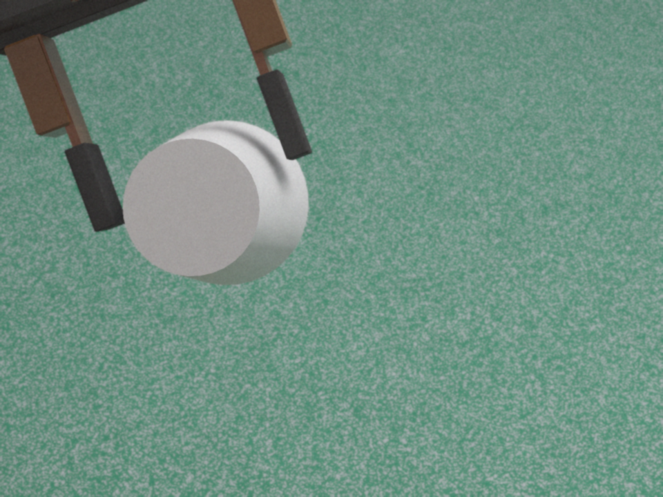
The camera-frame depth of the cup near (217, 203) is 51.2 cm.
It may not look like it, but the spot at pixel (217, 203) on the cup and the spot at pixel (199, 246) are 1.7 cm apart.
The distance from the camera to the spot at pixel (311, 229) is 231 cm.
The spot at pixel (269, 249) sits 56.4 cm from the camera.
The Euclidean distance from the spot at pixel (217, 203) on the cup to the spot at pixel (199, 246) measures 1.7 cm.
